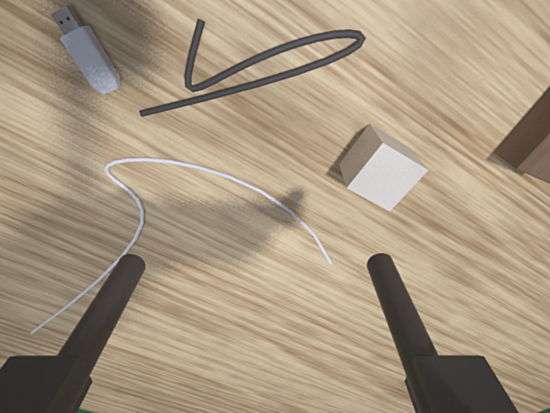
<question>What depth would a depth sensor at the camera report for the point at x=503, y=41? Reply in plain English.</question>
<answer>I'd estimate 18.4 cm.</answer>
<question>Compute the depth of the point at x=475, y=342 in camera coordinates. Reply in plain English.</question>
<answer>Close to 34.9 cm.</answer>
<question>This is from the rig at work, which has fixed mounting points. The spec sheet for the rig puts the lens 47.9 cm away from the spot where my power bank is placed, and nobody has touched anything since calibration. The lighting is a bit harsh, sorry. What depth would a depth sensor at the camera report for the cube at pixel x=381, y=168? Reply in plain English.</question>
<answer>Maybe 19.4 cm.</answer>
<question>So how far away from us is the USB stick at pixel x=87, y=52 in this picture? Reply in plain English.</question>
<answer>It's 18.8 cm away.</answer>
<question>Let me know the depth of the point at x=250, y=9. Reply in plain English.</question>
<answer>The camera is 18.1 cm from the point at x=250, y=9.</answer>
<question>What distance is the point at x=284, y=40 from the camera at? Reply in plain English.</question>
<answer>Roughly 18.9 cm.</answer>
